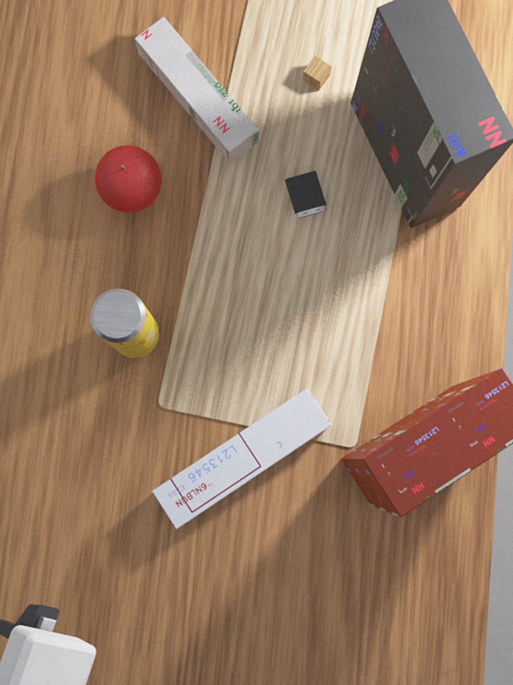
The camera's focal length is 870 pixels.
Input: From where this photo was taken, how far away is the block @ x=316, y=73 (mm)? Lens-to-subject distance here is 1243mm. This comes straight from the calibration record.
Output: 1243
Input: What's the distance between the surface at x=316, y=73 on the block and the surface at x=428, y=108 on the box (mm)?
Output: 308
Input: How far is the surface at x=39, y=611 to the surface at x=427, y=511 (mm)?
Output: 637
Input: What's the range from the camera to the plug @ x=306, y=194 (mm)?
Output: 1239
